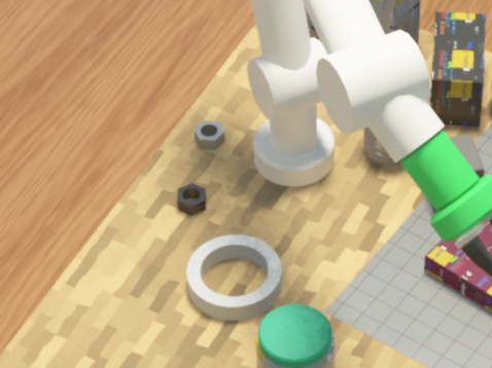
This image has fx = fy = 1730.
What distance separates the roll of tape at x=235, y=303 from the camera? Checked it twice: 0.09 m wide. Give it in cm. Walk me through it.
True span = 9.0 cm (given)
Edge pixels: (187, 277), (281, 277)
Span in pixels = 281 − 187 = 94 px
Distance from the camera = focal length × true span / span in pixels = 1730 × 9.0 / 94 = 165.6 cm
